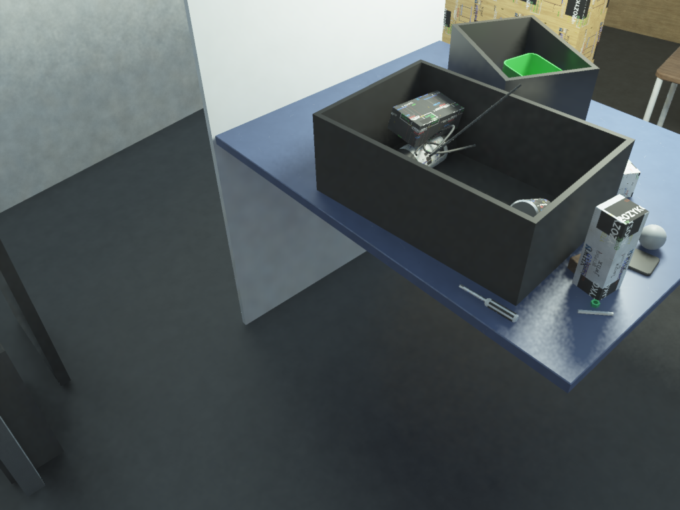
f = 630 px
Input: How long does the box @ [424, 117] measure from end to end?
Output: 0.19 m
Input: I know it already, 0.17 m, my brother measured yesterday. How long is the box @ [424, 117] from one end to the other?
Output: 0.17 m
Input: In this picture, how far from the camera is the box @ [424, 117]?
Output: 1.39 m
